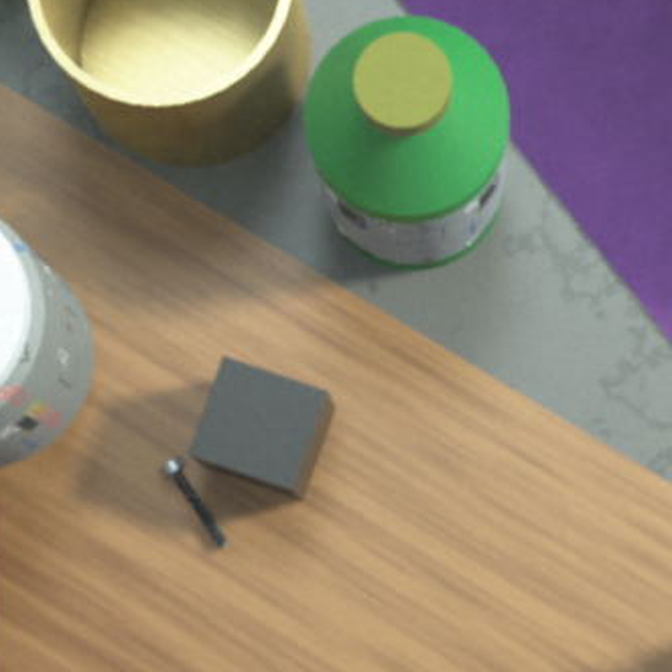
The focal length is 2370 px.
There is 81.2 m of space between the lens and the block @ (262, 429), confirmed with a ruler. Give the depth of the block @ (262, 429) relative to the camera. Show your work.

81.2 m can't be right, so I'll go by the picture.
Real span: about 4.4 cm
Endpoints: (205, 408), (320, 448)
Span in the image = sqrt((320 - 205)^2 + (448 - 408)^2) = 122 px
Distance from the camera = focal length * real span / span in the image = 2370 * 4.4 / 122 = 85.5 cm
